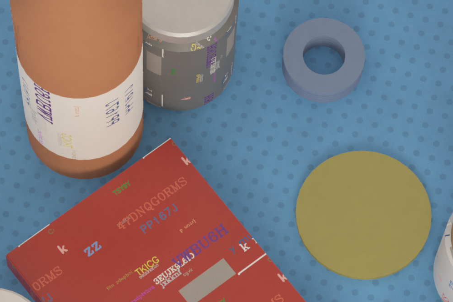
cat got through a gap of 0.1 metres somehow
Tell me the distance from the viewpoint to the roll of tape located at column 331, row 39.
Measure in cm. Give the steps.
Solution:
Real span ≈ 6.1 cm
Edges: (282, 52), (363, 67)
Span in pixels = √((363 − 282)² + (67 − 52)²) = 82 px
Focal length ≈ 2300 px
Distance from the camera = focal length × real span / span in pixels = 2300 × 6.1 / 82 = 171.1 cm
